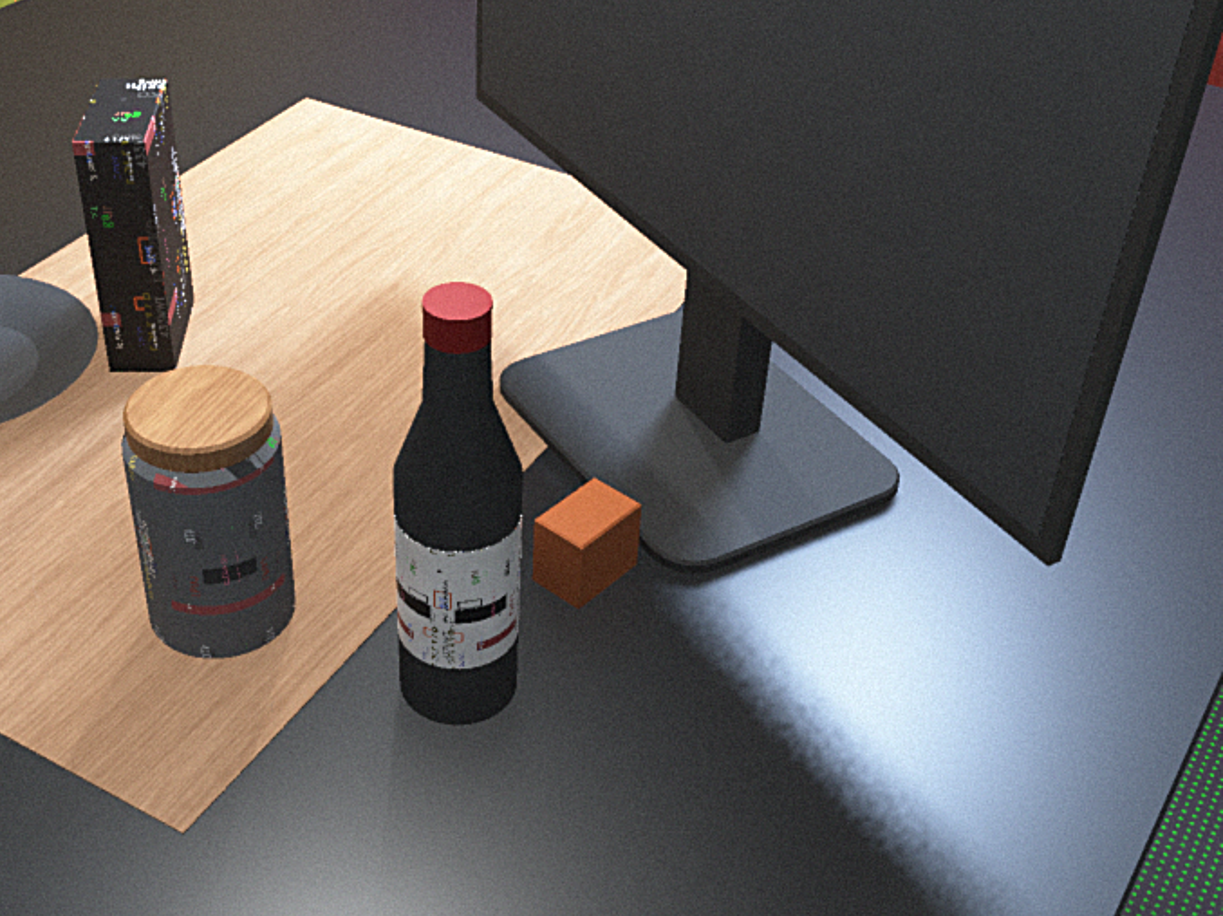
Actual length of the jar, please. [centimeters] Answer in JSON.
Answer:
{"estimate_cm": 14.9}
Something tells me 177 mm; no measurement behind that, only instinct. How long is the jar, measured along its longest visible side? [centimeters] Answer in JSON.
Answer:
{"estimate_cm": 14.9}
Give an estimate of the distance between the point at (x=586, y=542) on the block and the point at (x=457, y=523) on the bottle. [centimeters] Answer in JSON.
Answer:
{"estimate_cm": 13.8}
